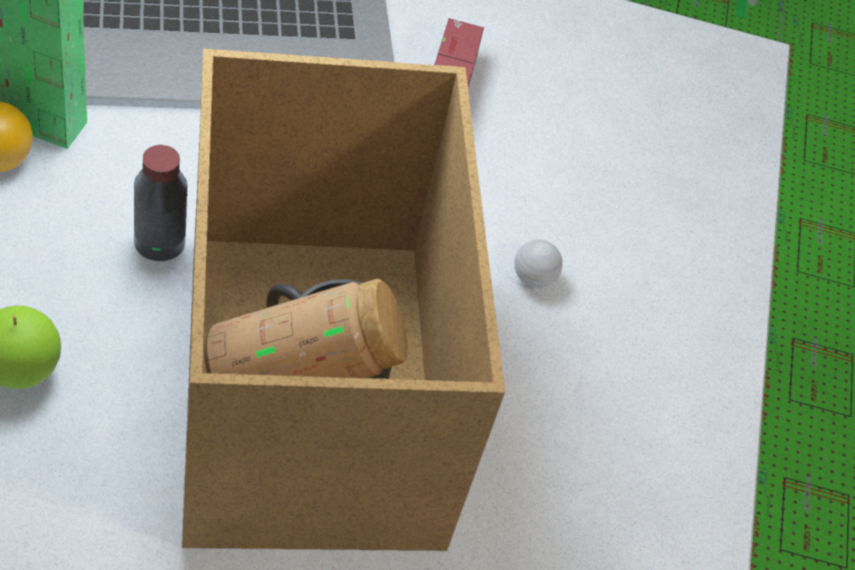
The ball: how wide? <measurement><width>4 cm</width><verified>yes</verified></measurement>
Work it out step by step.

True size ≈ 4.0 cm (as stated)
There's nothing to calculate: the width is 4.0 cm.
